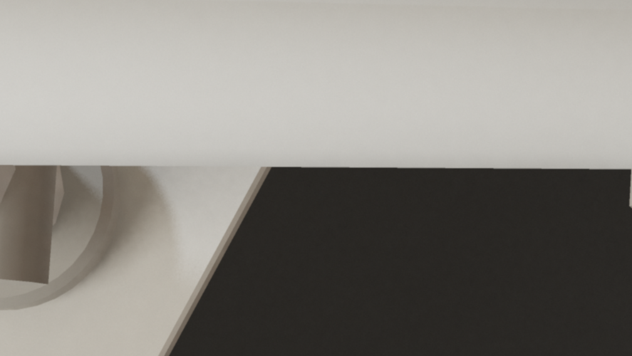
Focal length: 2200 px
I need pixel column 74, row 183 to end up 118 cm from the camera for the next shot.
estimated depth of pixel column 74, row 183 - 87 cm
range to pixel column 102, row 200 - 87 cm
